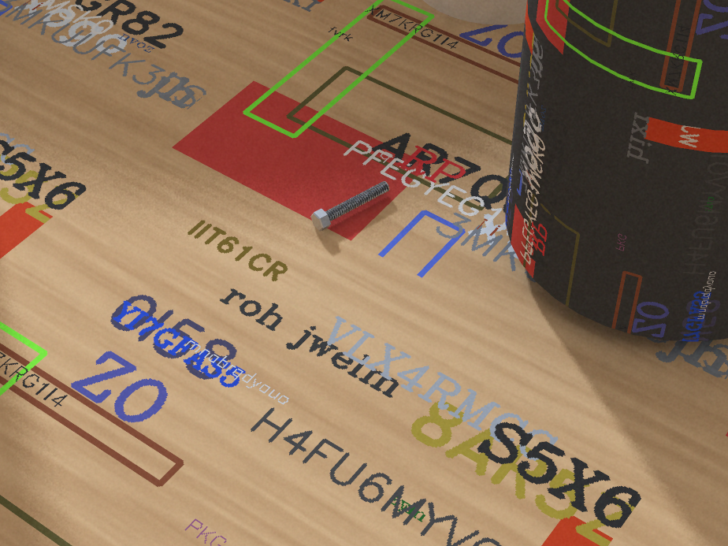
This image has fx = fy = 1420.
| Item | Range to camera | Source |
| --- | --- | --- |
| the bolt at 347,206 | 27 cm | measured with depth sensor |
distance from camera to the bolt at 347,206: 27 cm
